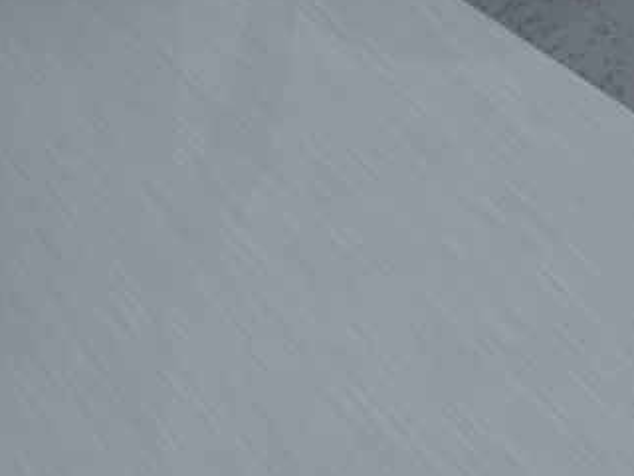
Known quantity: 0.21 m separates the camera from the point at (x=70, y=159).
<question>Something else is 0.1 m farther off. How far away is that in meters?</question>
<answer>0.31 m.</answer>
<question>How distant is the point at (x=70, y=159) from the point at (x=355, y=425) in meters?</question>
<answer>0.094 m.</answer>
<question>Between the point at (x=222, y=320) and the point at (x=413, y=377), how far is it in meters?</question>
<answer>0.044 m.</answer>
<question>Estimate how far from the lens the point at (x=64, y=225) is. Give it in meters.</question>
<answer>0.206 m.</answer>
